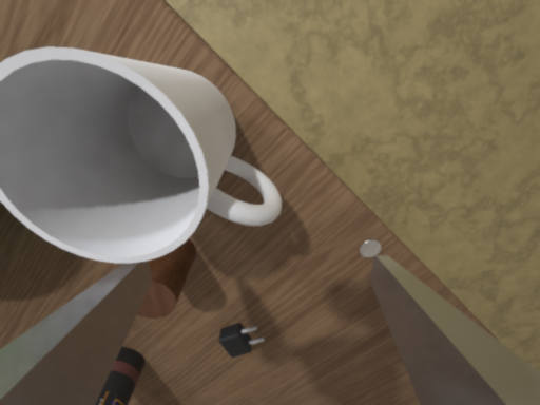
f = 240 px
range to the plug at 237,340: 24 cm.
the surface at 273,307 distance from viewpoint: 25 cm.
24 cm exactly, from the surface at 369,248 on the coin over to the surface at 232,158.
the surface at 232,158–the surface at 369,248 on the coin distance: 24 cm.
